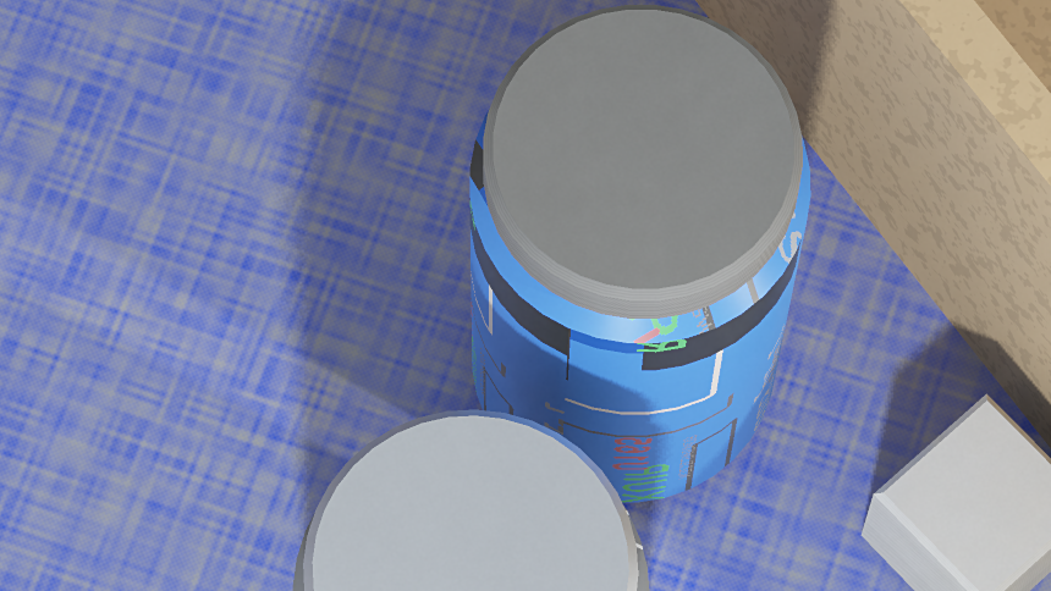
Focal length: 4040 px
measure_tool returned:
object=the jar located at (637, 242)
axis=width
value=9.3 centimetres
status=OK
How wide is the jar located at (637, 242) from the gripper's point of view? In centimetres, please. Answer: 9.3 centimetres
